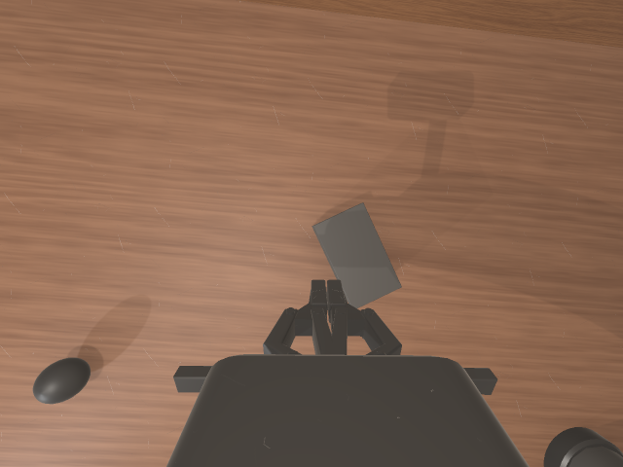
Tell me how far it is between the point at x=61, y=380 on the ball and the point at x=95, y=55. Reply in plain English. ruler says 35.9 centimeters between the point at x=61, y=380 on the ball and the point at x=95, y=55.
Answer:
Straight-line distance, the point at x=61, y=380 on the ball to the point at x=95, y=55: 35.9 centimeters.
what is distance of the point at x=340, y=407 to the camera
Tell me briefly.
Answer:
The camera depth at the point at x=340, y=407 is 6.8 centimeters.
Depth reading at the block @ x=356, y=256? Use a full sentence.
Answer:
The block @ x=356, y=256 has a depth from the camera of 23.7 centimeters.
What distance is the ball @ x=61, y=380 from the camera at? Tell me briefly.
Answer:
The ball @ x=61, y=380 is at a depth of 23.8 centimeters.
